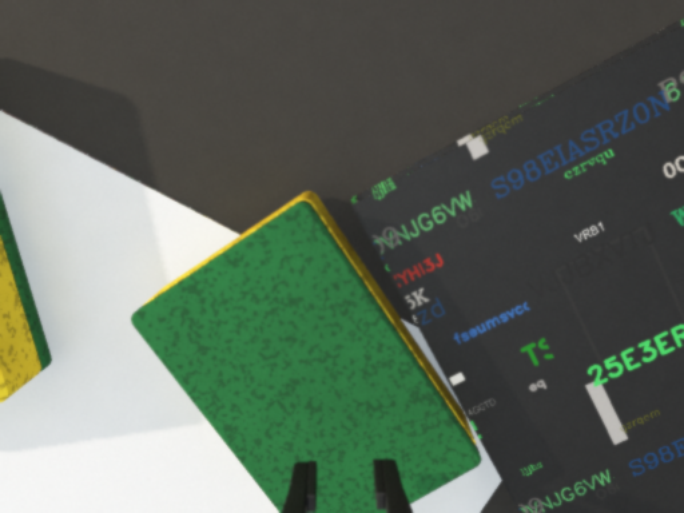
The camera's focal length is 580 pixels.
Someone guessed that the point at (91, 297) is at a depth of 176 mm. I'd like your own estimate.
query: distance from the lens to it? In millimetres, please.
Approximately 194 mm
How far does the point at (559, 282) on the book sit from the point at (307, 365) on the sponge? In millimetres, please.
Approximately 79 mm
